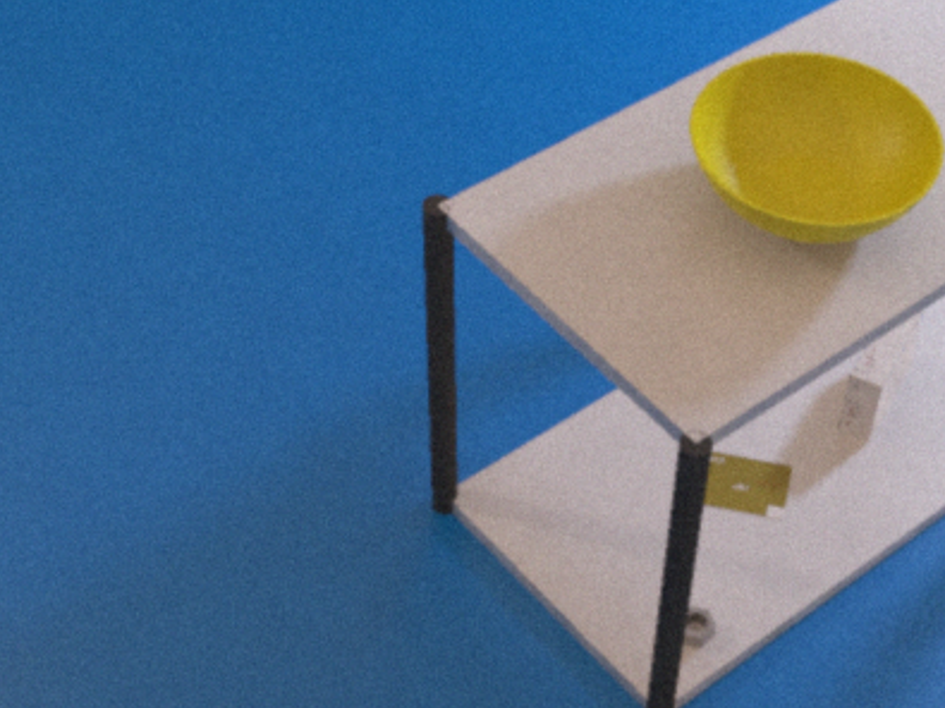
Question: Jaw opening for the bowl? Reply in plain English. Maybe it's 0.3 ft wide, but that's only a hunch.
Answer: Edge to edge, the bowl spans 0.5 ft.

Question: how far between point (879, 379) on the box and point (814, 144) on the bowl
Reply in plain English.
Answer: The Euclidean distance from point (879, 379) on the box to point (814, 144) on the bowl measures 0.8 ft.

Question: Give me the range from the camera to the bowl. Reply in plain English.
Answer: The range from the camera to the bowl is 4.3 ft.

